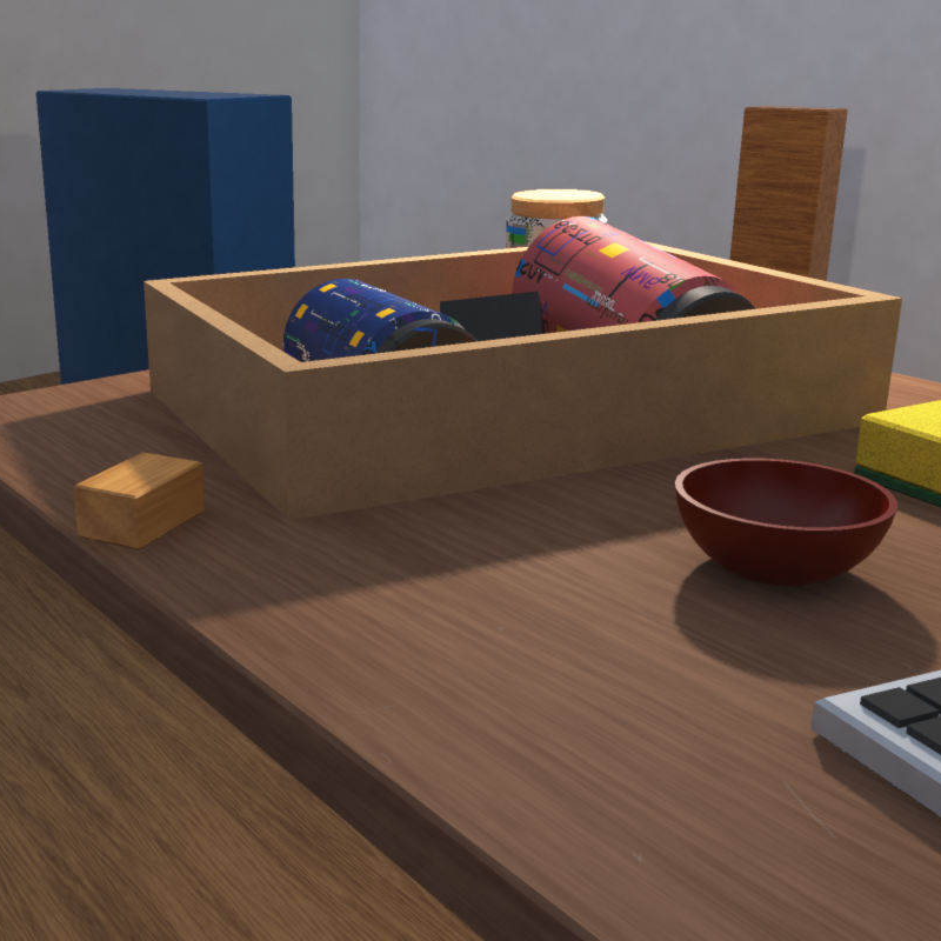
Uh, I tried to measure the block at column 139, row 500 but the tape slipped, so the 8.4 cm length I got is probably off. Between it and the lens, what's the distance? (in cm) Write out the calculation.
True span ≈ 6.7 cm
Edge pixels: (77, 531), (201, 471)
Span in the image = √((201 - 77)² + (531 - 471)²) = 138 px
Focal length ≈ 1220 px
Depth = focal length · true span / span in the image = 1220 · 6.7 / 138 = 59.2 cm
